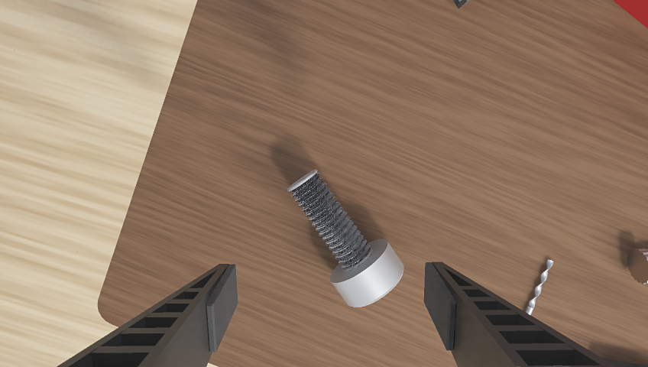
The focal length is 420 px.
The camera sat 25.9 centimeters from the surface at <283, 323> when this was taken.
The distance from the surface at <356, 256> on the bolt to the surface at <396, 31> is 12.4 centimeters.
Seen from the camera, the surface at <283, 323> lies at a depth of 25.9 centimeters.
